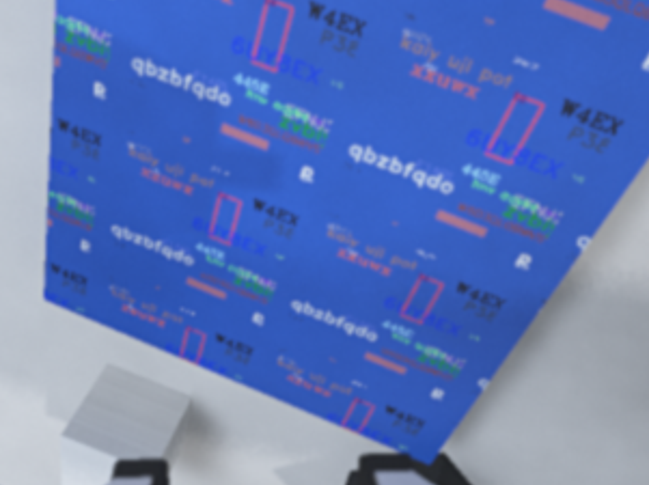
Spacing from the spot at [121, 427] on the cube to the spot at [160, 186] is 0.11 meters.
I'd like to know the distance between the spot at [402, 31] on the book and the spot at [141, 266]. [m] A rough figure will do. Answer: 0.11 meters
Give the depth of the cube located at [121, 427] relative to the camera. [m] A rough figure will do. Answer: 0.29 meters
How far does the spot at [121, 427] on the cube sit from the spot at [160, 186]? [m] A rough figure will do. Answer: 0.11 meters
